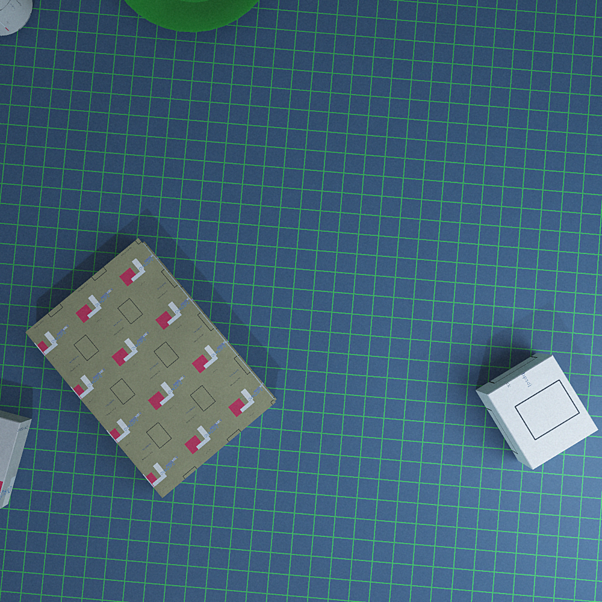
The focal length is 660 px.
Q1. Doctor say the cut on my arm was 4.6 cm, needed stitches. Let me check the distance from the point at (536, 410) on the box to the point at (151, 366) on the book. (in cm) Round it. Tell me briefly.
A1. Roughly 36 cm.

